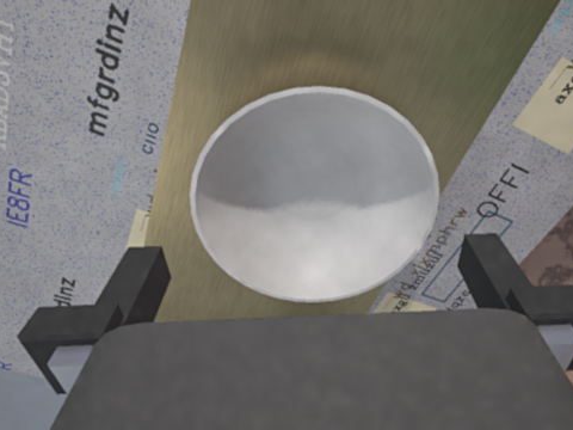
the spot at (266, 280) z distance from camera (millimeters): 286
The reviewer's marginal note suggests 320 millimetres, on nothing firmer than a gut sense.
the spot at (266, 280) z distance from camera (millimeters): 286
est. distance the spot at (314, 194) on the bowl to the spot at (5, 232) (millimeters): 235
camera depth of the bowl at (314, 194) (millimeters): 284
